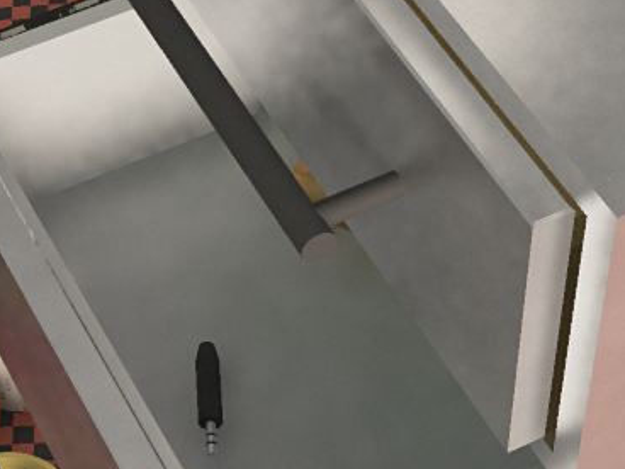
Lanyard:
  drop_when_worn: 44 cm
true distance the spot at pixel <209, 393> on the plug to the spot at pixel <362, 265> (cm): 8.4
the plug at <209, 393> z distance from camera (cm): 70.1
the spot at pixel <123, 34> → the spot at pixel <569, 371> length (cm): 26.7
